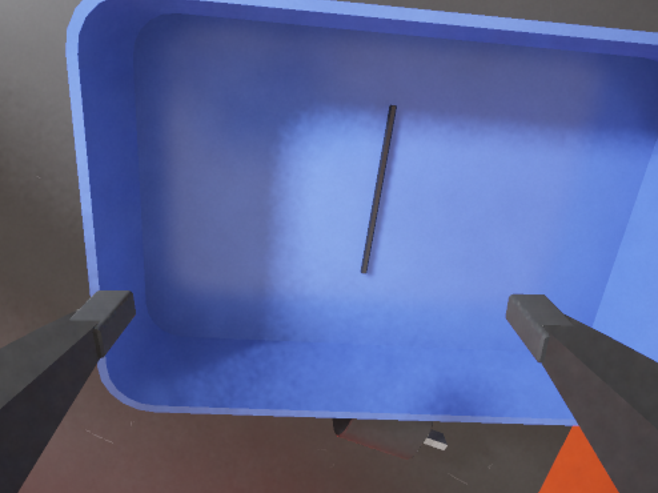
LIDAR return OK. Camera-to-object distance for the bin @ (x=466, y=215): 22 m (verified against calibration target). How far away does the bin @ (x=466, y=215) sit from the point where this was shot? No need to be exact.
That 22 m doesn't fit this picture. I'd estimate 22 cm.
